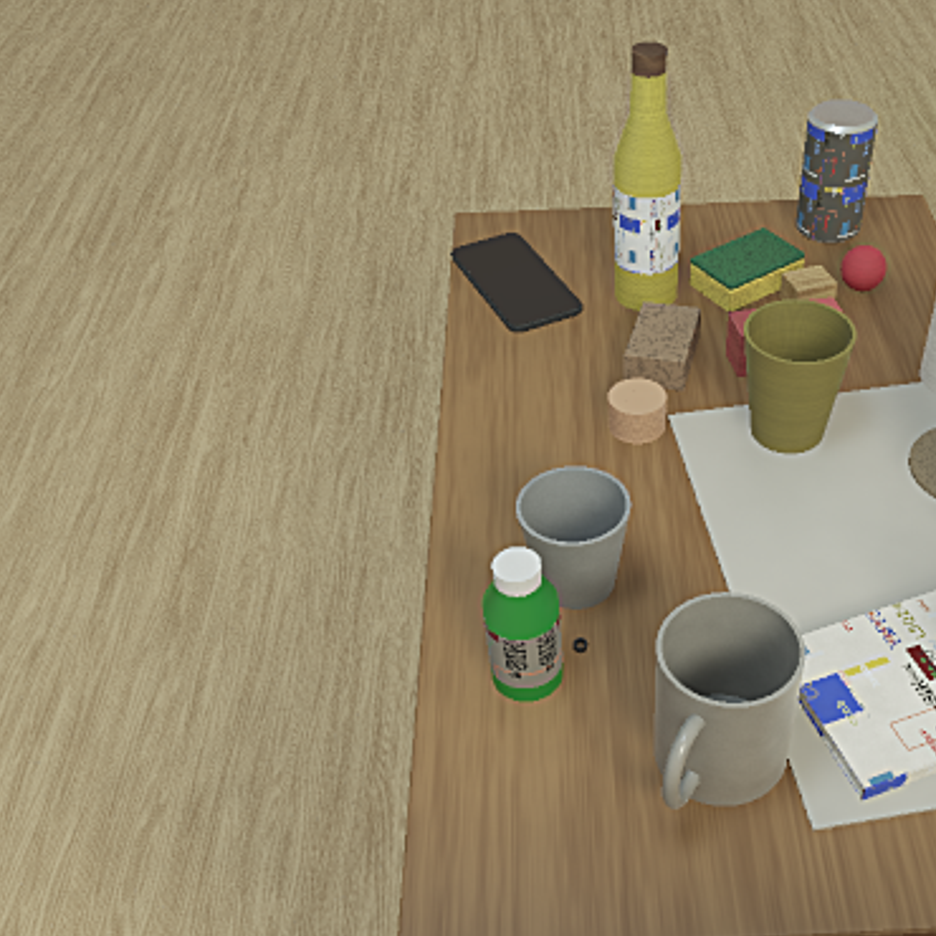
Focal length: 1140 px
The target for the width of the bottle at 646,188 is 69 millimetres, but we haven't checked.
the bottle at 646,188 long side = 223 millimetres
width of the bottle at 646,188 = 55 millimetres
